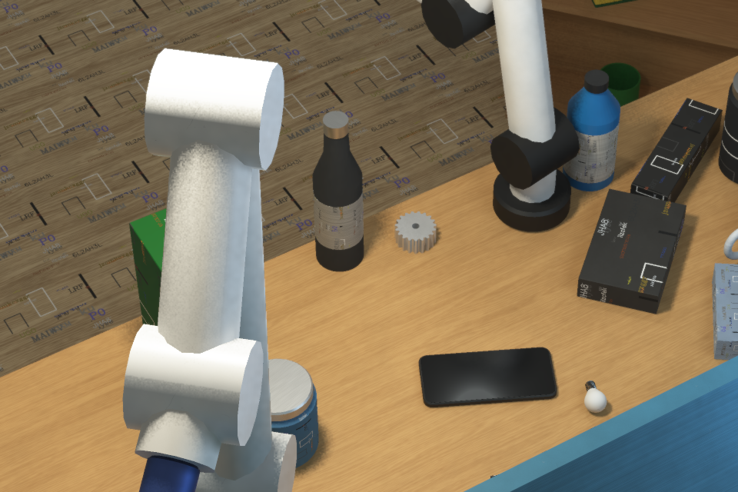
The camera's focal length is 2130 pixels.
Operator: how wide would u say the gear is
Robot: I'd estimate 0.05 meters.
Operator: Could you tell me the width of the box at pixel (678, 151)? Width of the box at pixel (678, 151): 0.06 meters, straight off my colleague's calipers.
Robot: 0.06 meters, going by the figure you gave.
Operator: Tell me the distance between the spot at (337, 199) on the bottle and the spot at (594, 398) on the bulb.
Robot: I get 0.4 meters.
